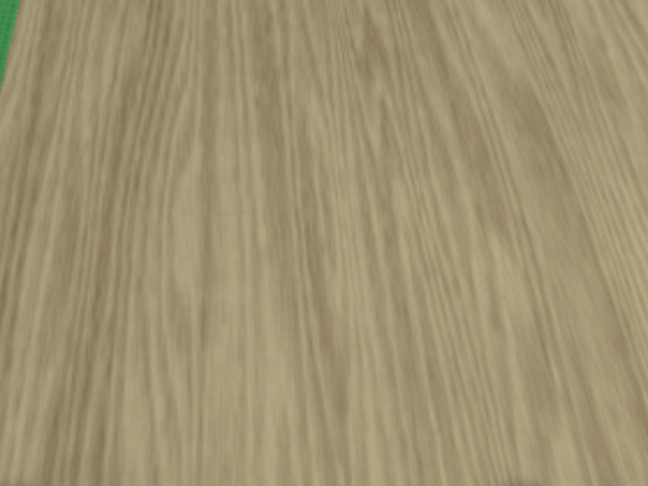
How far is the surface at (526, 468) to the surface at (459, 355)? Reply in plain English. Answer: Close to 37 mm.
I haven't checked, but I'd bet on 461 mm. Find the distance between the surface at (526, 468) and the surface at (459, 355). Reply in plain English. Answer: Around 37 mm, point to point.
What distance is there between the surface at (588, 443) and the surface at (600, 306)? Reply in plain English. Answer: I get 44 mm.
